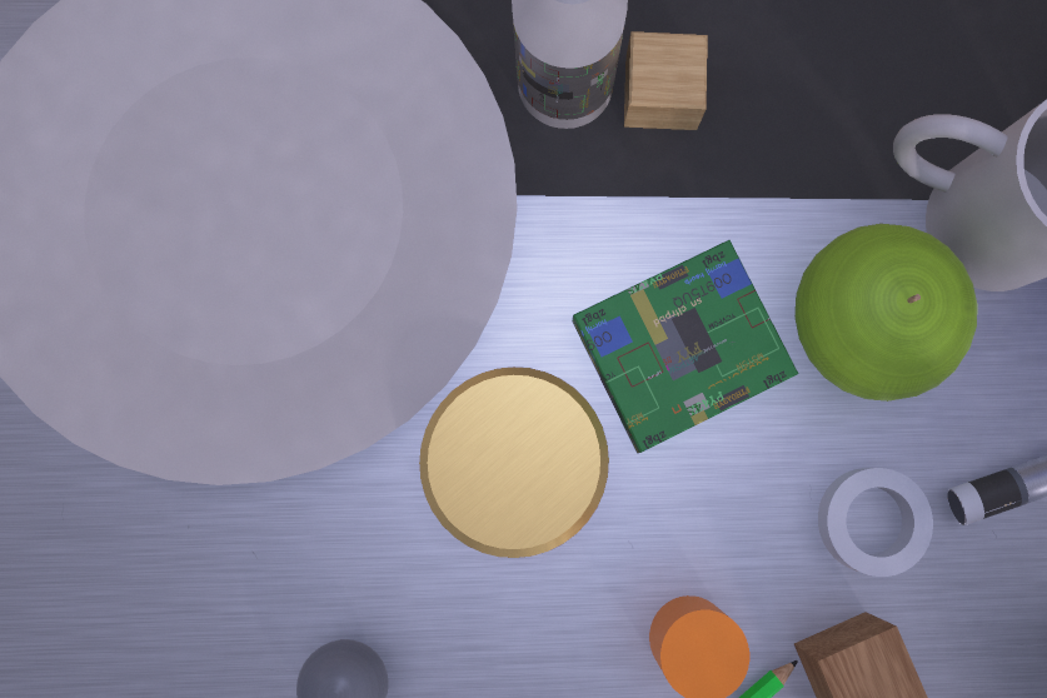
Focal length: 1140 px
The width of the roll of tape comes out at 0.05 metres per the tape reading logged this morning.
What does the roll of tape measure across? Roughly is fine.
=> 0.05 metres
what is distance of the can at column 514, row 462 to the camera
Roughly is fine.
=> 0.48 metres
